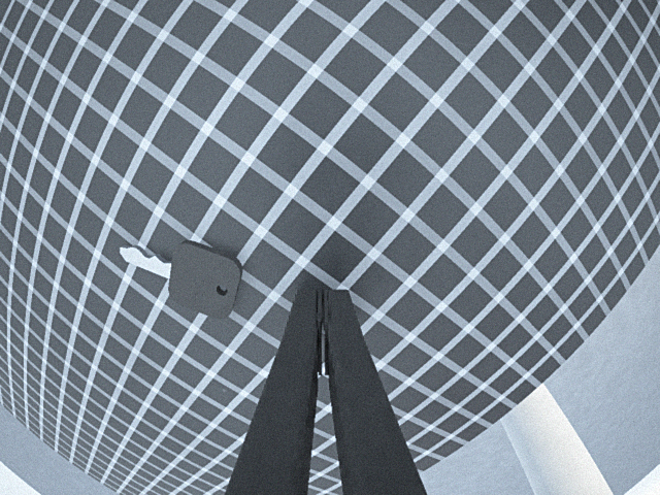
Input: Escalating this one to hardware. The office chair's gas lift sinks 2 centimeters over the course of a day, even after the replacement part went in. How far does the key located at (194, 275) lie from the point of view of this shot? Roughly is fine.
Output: 10 centimeters.
